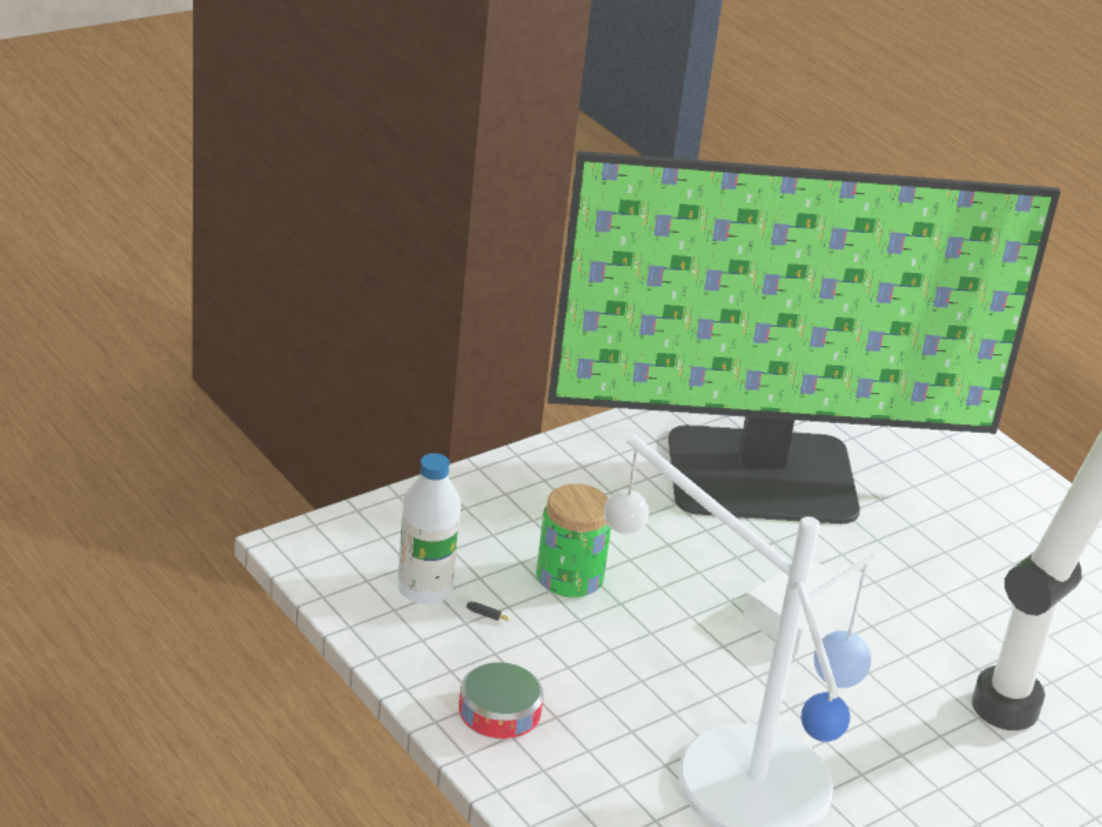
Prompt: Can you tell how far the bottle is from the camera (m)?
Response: 2.3 metres

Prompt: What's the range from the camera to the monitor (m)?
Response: 2.46 metres

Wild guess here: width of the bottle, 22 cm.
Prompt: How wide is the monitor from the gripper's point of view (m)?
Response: 0.53 metres

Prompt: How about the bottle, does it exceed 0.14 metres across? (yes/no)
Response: No

